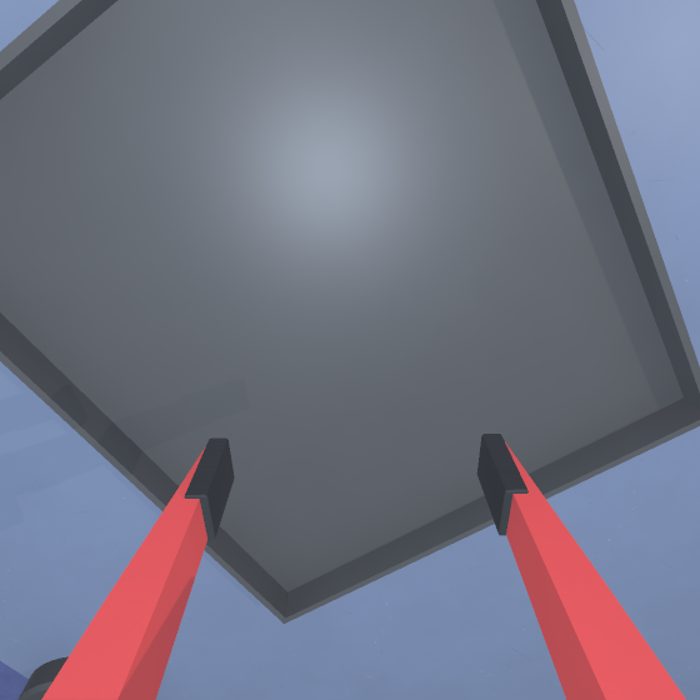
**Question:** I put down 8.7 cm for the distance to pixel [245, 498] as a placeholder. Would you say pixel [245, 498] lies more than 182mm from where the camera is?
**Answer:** yes

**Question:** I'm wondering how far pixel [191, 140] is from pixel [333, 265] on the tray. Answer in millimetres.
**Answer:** Approximately 83mm.

